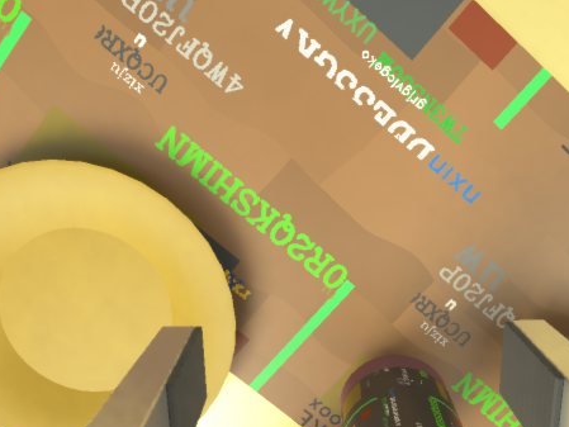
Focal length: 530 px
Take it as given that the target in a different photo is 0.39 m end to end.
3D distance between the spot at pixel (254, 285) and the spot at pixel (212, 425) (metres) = 0.097
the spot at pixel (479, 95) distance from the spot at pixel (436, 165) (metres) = 0.041
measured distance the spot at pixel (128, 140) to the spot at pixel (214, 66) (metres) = 0.061
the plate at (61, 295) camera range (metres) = 0.311
